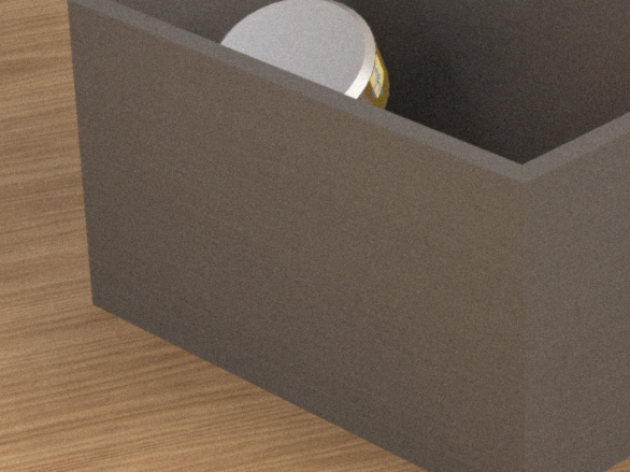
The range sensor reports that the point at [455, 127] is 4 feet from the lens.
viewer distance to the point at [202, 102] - 4 feet
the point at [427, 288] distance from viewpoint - 3 feet
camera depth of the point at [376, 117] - 3 feet
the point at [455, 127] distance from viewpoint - 4 feet
